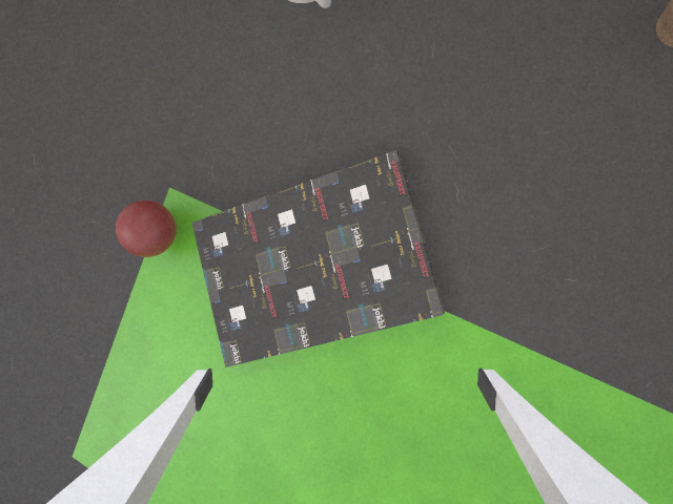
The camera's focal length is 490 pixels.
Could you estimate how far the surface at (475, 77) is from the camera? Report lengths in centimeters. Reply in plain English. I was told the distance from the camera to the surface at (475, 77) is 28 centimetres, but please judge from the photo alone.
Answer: 40.6 centimetres, roughly.
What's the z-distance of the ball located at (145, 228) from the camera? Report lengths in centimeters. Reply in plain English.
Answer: Looks like 44.7 centimetres.
